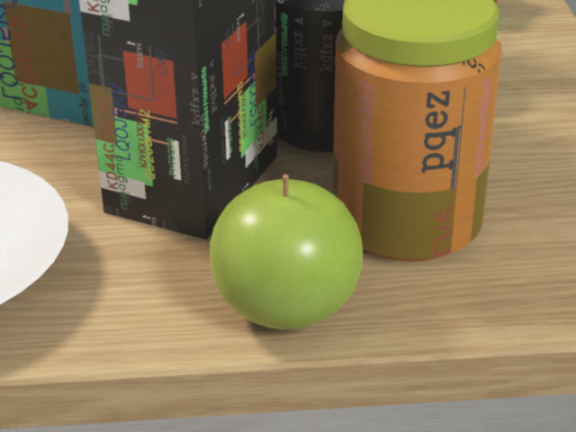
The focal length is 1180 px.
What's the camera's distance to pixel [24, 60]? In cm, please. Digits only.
68.8
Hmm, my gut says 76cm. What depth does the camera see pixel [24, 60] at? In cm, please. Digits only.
68.8
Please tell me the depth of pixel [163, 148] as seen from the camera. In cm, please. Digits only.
58
